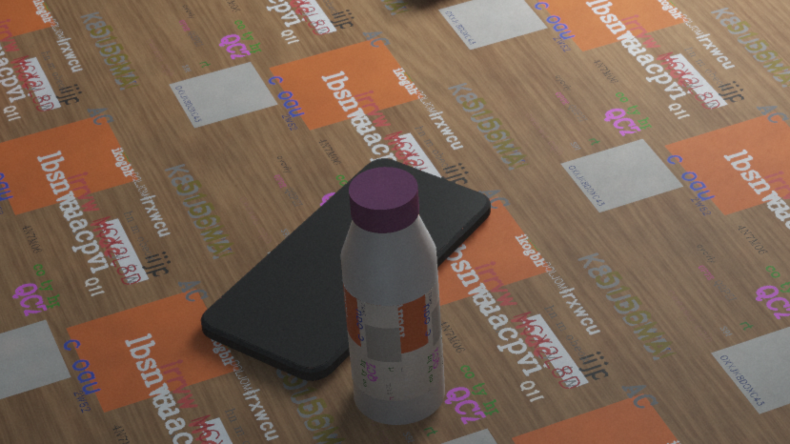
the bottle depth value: 1001 millimetres
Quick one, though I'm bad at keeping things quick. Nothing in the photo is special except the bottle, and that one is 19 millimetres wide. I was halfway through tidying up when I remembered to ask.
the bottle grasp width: 19 millimetres
